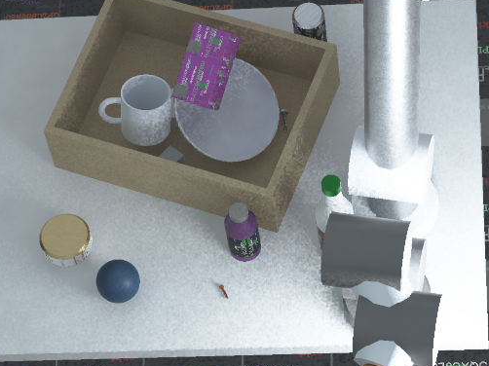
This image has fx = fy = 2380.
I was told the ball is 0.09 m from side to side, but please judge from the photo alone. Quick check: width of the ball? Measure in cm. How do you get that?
Distance from the camera ~ 383.6 cm
Opposite edges: (96, 281), (139, 281)
Size in pixels = 139 - 96 = 43 px
True size = distance from the camera * size in pixels / focal length = 383.6 * 43 / 2380 = 6.9 cm
